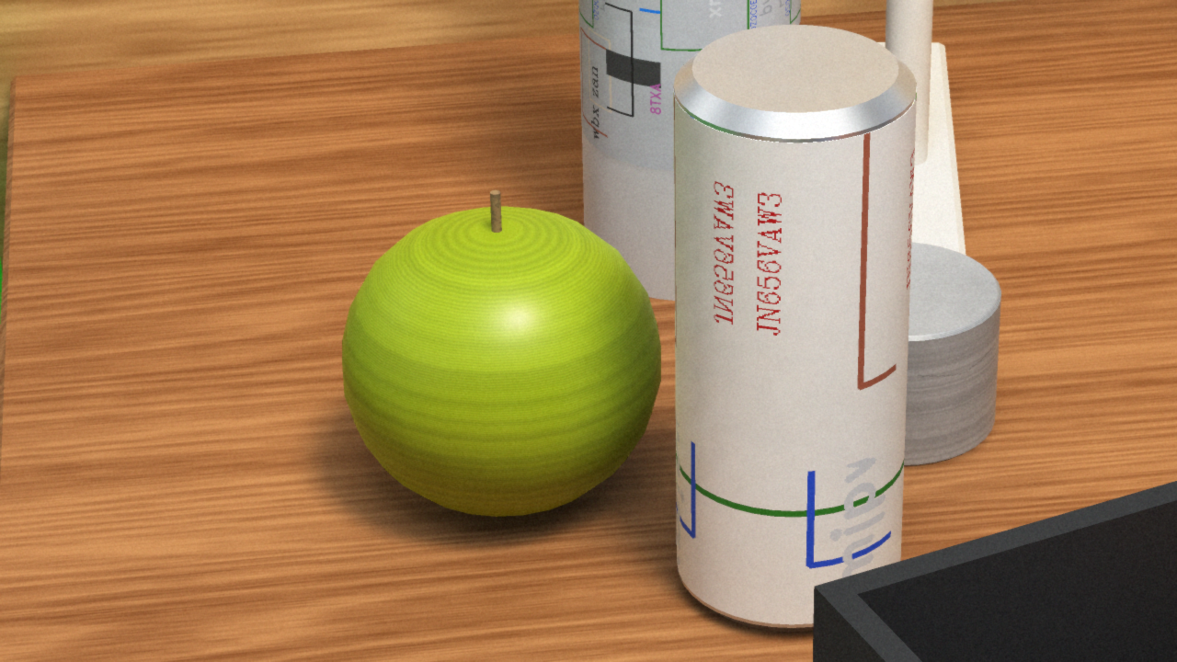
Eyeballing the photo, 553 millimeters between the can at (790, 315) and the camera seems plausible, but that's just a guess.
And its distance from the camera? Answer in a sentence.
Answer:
The camera depth at the can at (790, 315) is 705 millimeters.
